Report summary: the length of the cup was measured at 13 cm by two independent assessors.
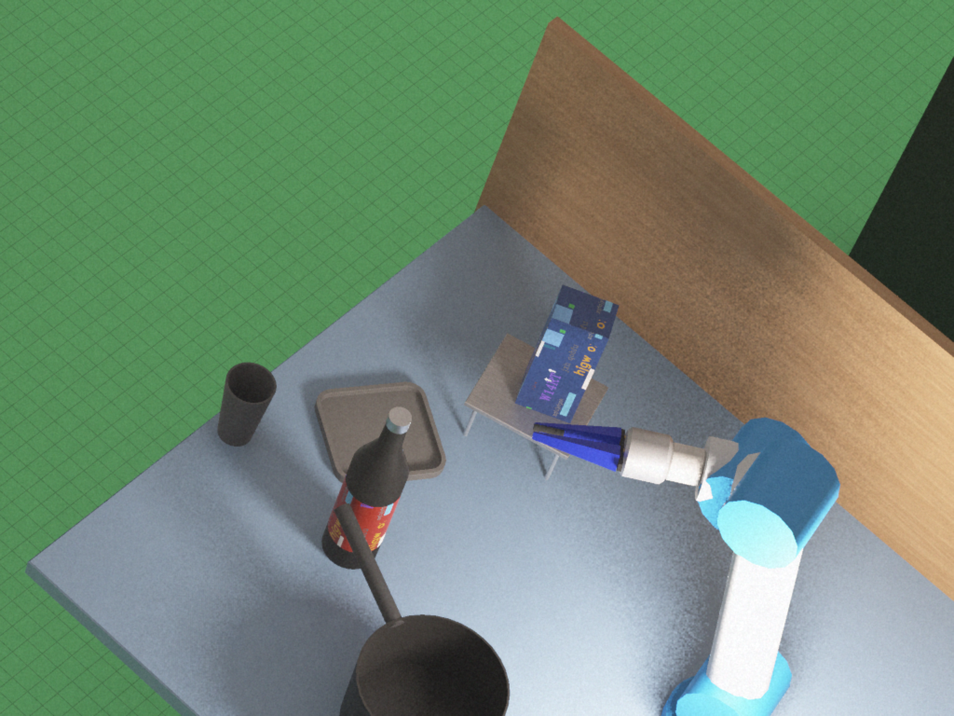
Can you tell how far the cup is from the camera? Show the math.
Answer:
Physical size ≈ 13.0 cm (given)
Edge pixels: (222, 440), (260, 364)
Size in the image = √((260 - 222)² + (440 - 364)²) = 85 px
Focal length ≈ 3800 px
Distance = focal length × physical size / size in the image = 3800 × 13.0 / 85 = 581.2 cm
